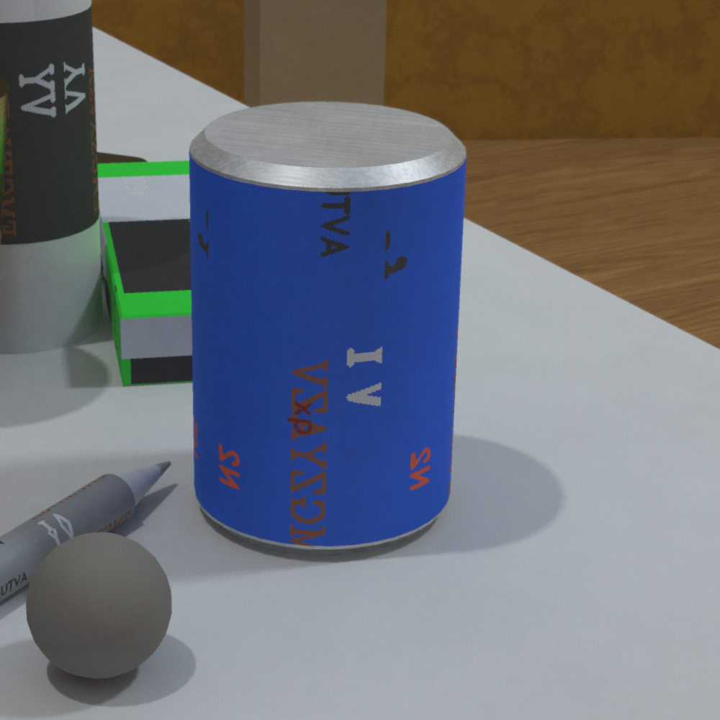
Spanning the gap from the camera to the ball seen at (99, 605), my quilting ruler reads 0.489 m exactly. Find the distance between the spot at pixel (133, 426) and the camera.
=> 0.674 m from the camera.
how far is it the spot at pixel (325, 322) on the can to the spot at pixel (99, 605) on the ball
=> Straight line: 0.117 m.
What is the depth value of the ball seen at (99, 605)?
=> The answer is 0.489 m.
